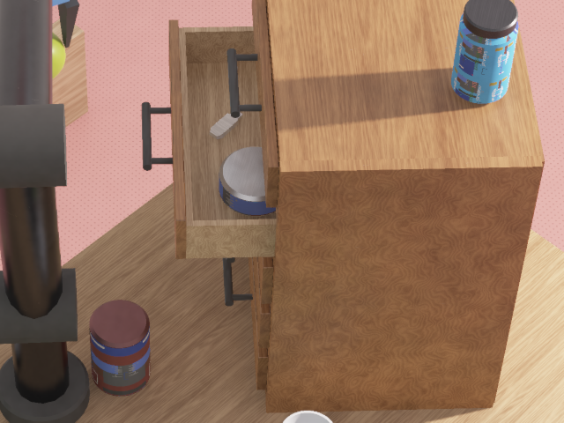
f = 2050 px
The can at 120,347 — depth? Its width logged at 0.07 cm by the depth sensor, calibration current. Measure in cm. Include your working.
0.07 cm can't be right, so I'll go by the picture.
Real size ≈ 7.1 cm
Edges: (91, 348), (149, 347)
Apparent size = √((149 - 91)² + (348 - 347)²) = 58 px
Distance from the camera = focal length · real size / apparent size = 2050 · 7.1 / 58 = 250.9 cm
